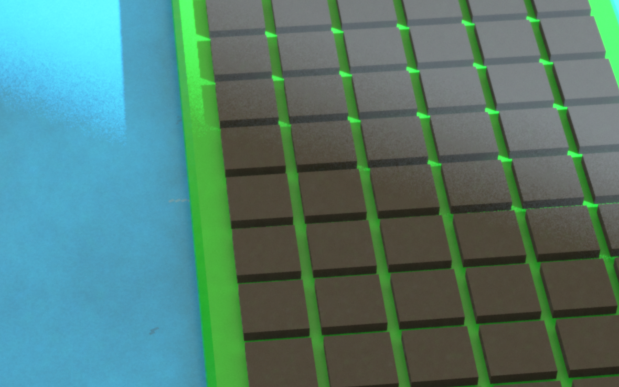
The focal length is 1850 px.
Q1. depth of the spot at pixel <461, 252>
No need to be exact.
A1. 47 cm

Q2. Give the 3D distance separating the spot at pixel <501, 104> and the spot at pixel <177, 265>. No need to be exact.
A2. 10 cm

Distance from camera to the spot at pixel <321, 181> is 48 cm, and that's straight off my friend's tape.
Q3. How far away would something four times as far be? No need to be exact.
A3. 192 cm

